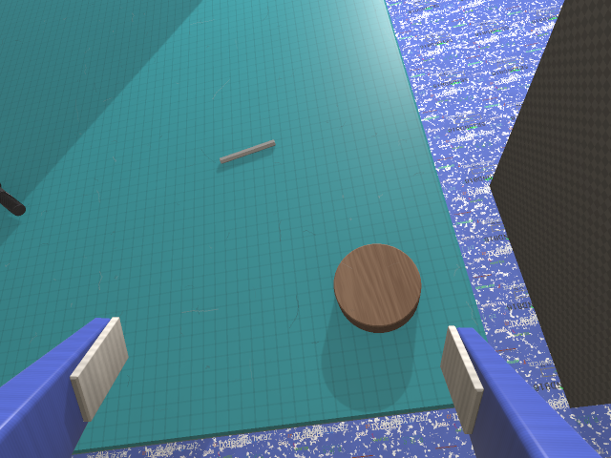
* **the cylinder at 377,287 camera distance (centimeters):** 28
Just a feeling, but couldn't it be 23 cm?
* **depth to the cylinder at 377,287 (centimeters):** 28
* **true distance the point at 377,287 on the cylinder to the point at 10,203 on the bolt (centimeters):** 34
